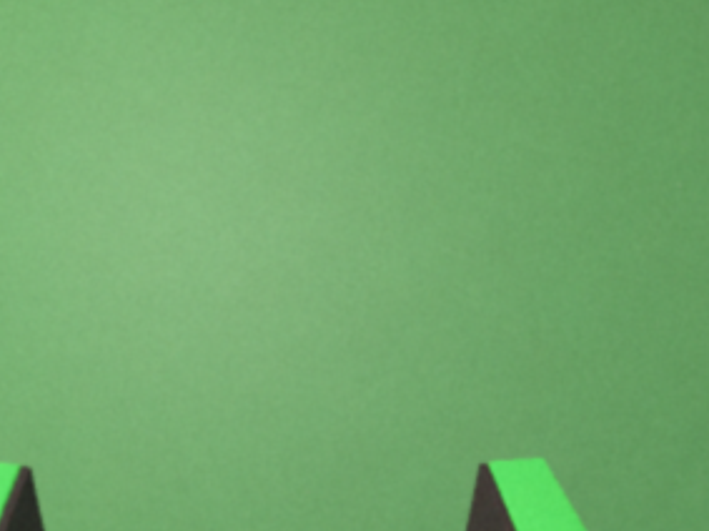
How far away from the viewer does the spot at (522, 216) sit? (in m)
0.276m.
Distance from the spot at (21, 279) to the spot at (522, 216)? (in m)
0.215m.
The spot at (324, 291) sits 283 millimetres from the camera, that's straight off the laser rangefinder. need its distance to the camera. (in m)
0.283m.
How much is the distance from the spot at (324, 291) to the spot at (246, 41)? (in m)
0.119m.
